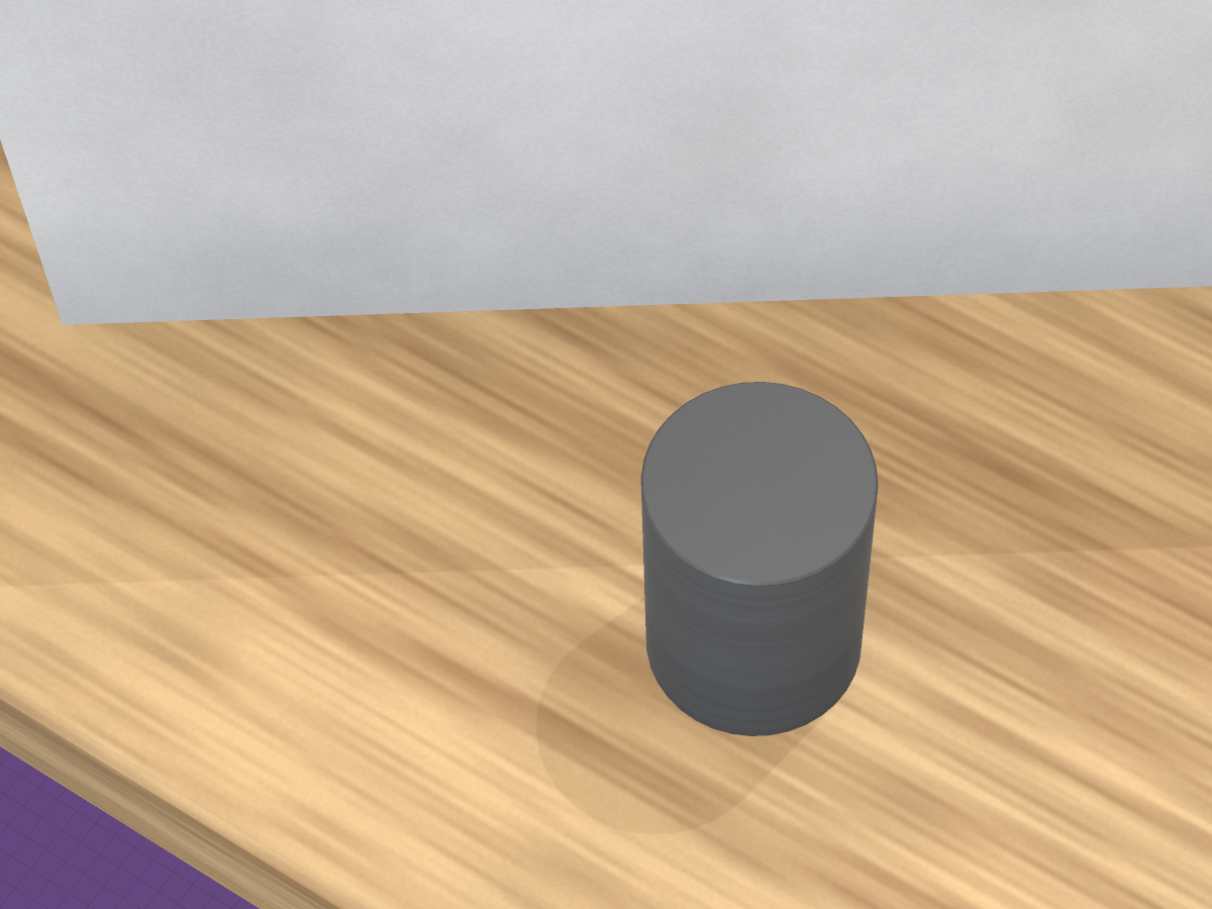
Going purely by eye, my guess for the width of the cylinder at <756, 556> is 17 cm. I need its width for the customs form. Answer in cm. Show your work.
Depth ~ 44.0 cm
Endpoints: (643, 559), (870, 559)
Apparent size = 870 - 643 = 227 px
Focal length ~ 2900 px
Real size = depth * apparent size / focal length = 44.0 * 227 / 2900 = 3.4 cm
